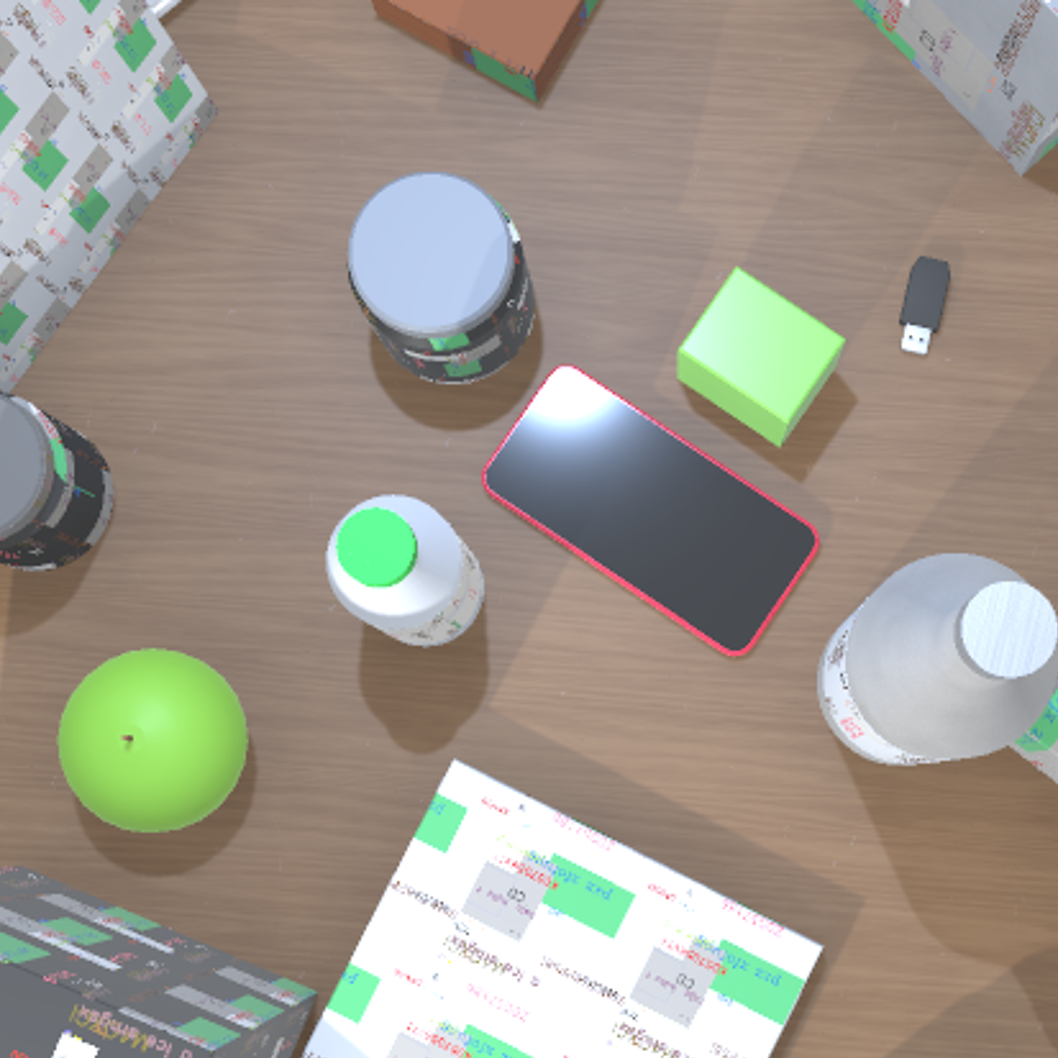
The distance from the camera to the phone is 0.909 m.
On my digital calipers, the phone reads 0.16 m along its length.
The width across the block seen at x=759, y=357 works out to 0.065 m.
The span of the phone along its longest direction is 0.16 m.
